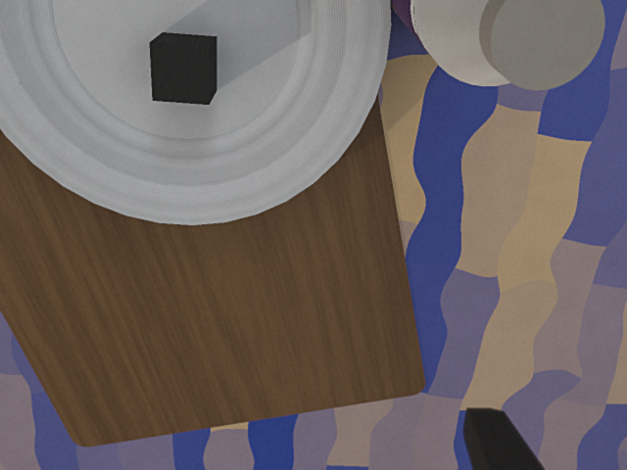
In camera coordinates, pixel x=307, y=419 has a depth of 44 centimetres.
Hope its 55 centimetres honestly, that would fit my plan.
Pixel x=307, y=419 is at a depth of 44 centimetres.
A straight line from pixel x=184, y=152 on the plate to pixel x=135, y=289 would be 10 centimetres long.
